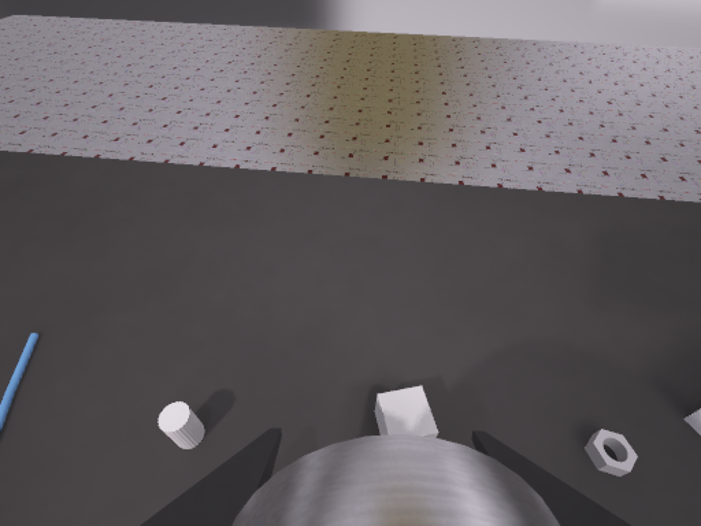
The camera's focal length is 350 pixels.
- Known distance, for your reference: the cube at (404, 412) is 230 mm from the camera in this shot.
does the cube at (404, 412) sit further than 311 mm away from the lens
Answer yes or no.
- no
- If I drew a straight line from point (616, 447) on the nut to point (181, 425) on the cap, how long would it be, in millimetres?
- I get 288 mm.
